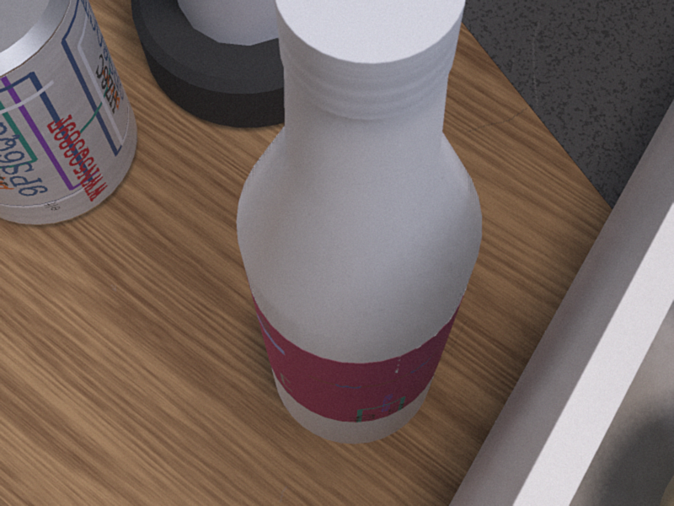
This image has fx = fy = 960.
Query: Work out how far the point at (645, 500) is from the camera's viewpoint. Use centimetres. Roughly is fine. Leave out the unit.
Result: 34
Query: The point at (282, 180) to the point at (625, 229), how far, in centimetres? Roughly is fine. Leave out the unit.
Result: 8
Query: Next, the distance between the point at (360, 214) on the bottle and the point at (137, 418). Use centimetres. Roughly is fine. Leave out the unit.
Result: 19
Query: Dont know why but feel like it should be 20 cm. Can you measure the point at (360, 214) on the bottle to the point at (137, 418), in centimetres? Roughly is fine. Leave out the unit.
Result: 19
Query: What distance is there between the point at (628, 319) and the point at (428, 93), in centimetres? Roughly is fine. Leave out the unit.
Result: 5
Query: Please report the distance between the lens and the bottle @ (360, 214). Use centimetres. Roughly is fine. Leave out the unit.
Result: 19
